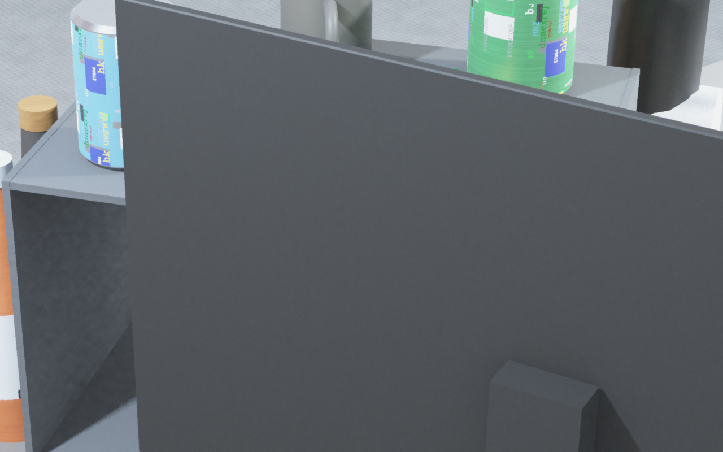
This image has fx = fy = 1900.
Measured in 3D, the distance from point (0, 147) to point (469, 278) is 2681 millimetres.
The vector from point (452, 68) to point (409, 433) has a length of 449 millimetres.
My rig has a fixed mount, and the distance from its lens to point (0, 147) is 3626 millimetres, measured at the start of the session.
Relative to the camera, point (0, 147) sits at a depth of 3626 millimetres.
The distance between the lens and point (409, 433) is 1129 millimetres.
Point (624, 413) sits 1046 millimetres from the camera.
